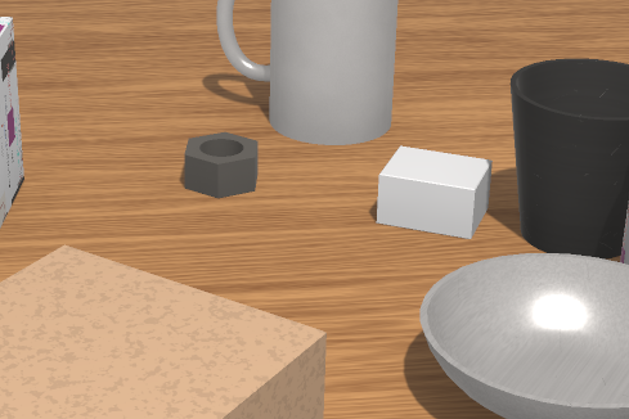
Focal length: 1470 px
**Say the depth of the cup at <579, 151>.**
Depth: 27.8 inches.

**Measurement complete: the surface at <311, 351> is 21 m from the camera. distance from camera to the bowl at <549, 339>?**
About 25.9 inches from the camera.

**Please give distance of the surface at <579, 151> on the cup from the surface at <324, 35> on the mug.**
About 7.5 inches apart.

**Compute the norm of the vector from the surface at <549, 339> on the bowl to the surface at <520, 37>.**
About 16.8 inches.

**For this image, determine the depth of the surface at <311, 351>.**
That 21 m doesn't fit this picture. I'd estimate 21.1 inches.

